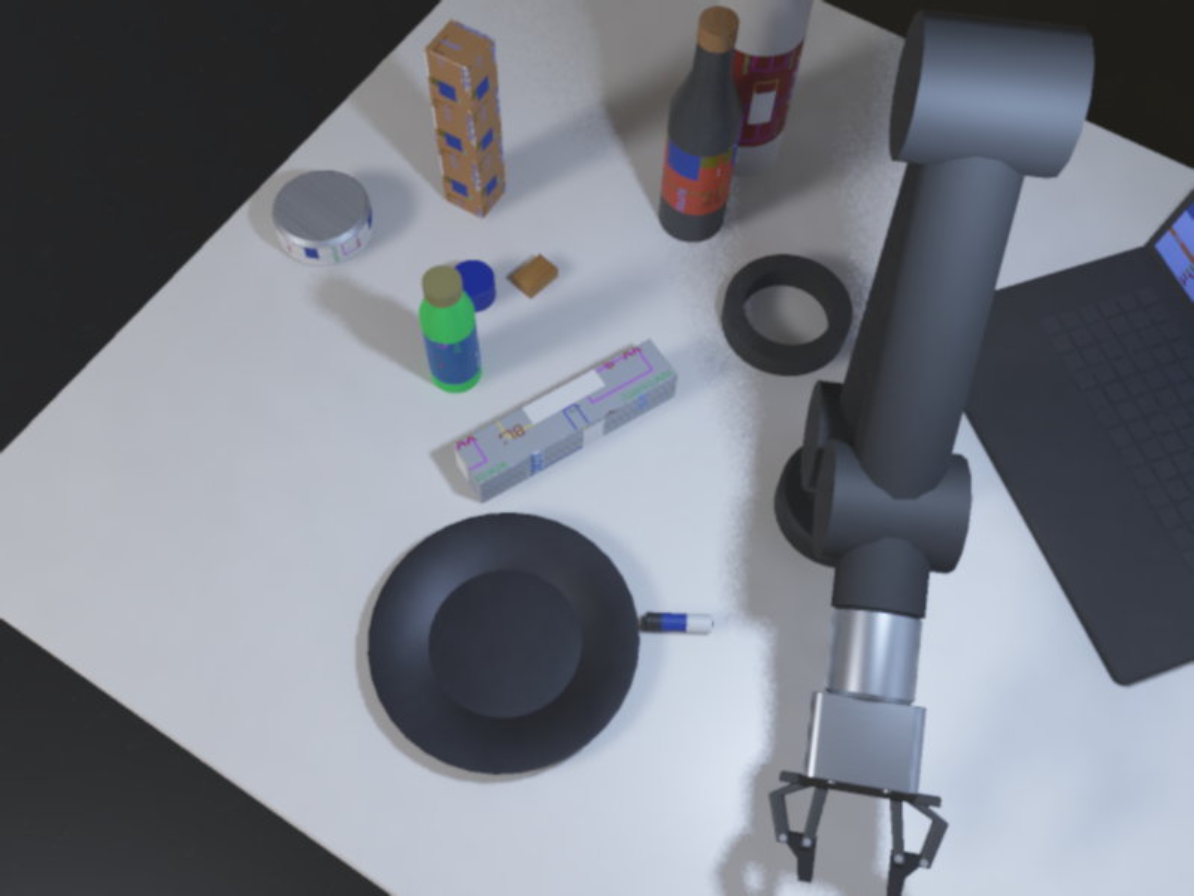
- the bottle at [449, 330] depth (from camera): 92 cm.
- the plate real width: 20.2 cm.
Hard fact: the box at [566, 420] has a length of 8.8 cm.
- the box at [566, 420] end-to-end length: 8.8 cm.
